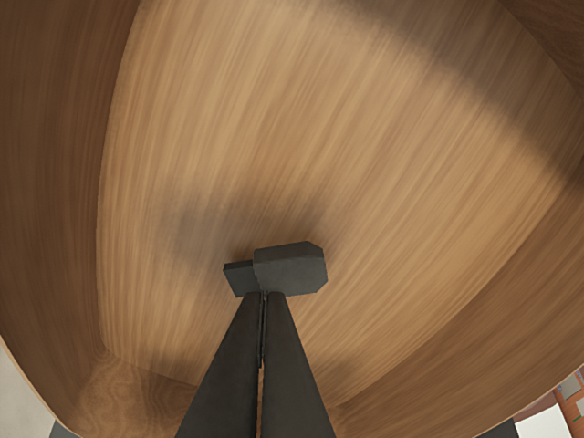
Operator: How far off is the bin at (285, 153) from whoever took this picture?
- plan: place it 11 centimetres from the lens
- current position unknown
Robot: 10.9 centimetres
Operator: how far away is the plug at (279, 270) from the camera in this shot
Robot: 12.5 centimetres
